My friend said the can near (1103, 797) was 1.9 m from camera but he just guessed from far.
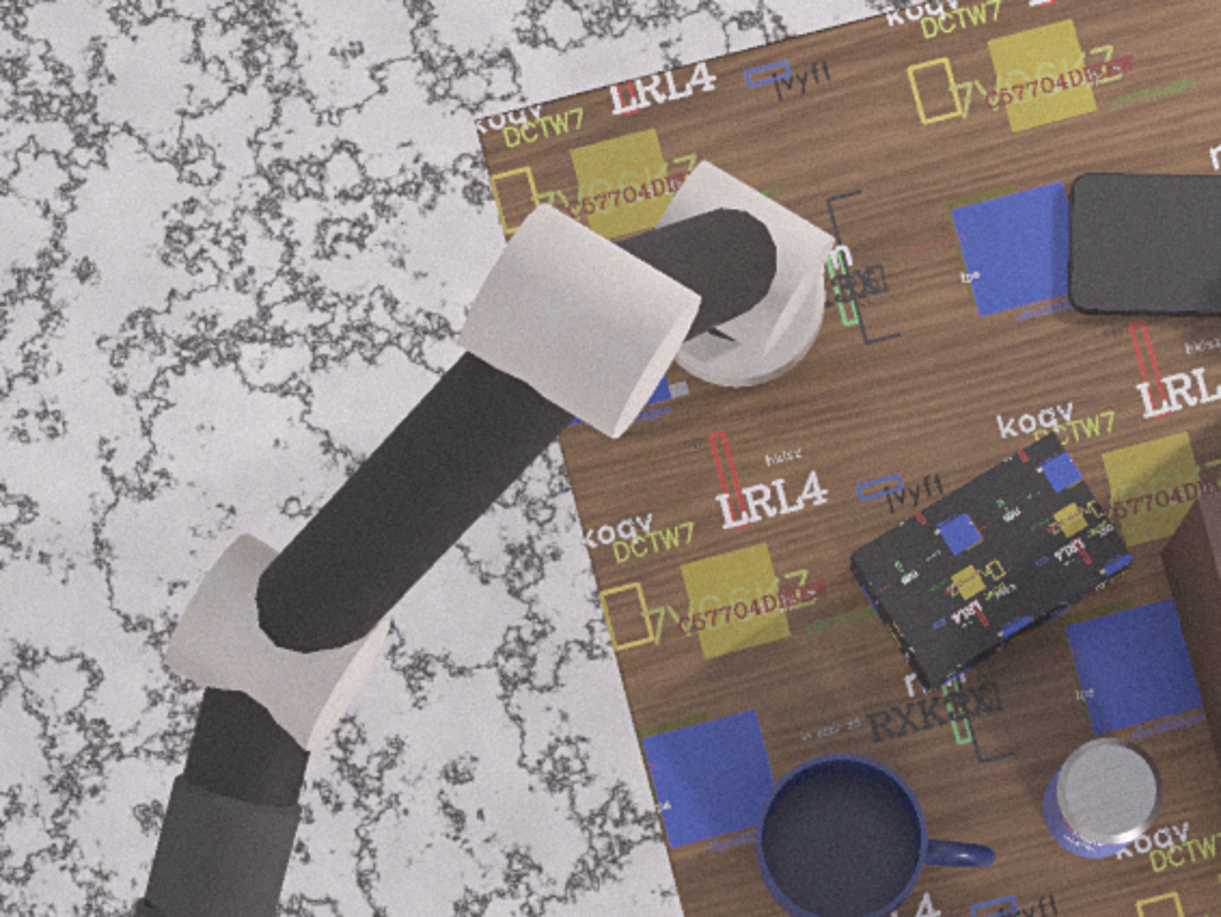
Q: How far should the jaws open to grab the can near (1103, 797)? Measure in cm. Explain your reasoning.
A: Distance ~ 220.7 cm
Endpoints: (1065, 761), (1138, 834)
Apparent span = sqrt((1138 - 1065)**2 + (834 - 761)**2) = 103 px
Focal length ~ 4450 px
Actual span = distance * apparent span / focal length = 220.7 * 103 / 4450 = 5.1 cm
